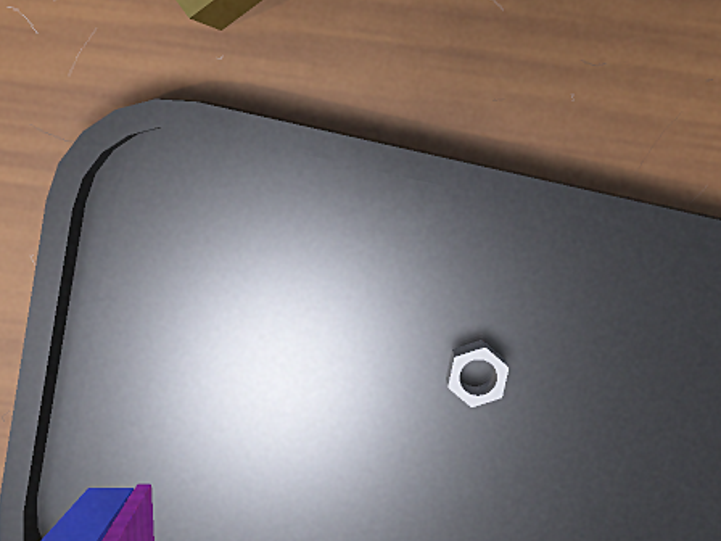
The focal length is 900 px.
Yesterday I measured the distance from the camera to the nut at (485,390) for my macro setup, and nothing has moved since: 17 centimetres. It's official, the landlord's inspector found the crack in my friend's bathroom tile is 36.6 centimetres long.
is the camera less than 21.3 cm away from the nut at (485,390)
Yes
